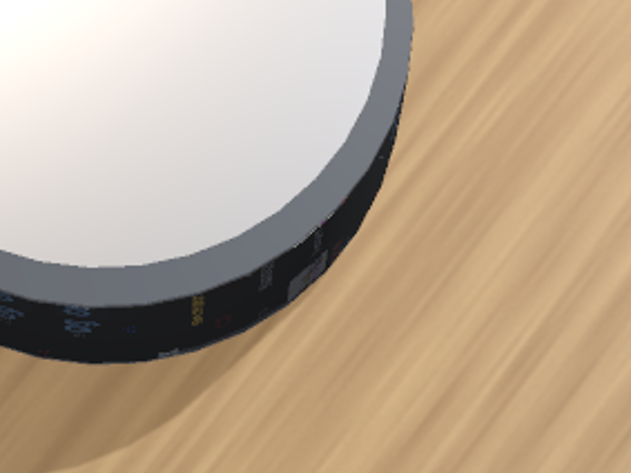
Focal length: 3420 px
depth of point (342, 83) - 462 millimetres
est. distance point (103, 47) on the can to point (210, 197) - 26 millimetres
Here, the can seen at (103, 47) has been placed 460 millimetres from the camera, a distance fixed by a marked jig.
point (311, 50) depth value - 461 millimetres
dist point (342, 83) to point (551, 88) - 50 millimetres
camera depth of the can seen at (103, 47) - 460 millimetres
